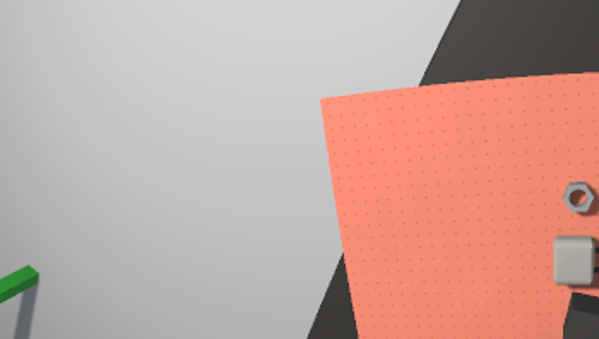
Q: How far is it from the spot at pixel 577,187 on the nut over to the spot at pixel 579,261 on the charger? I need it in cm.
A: around 4.3 cm
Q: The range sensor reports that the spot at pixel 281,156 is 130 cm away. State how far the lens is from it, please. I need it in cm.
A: 130 cm
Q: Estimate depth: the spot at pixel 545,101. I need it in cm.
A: around 31.4 cm
